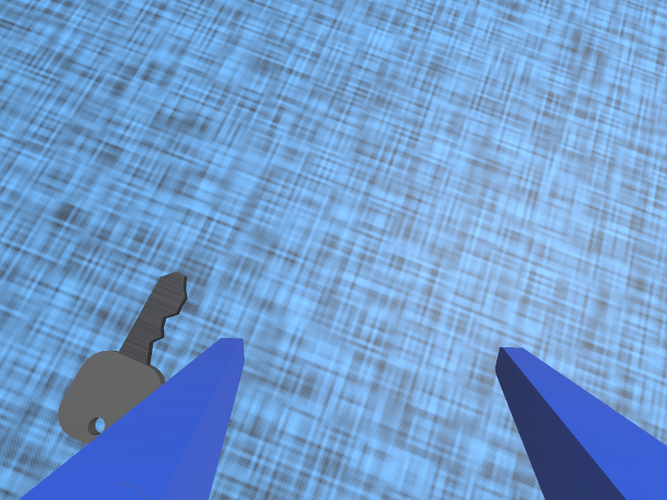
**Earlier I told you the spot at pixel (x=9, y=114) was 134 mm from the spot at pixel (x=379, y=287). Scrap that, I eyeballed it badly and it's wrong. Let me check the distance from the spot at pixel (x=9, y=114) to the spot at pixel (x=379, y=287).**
121 mm.

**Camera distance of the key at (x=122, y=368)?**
103 mm.

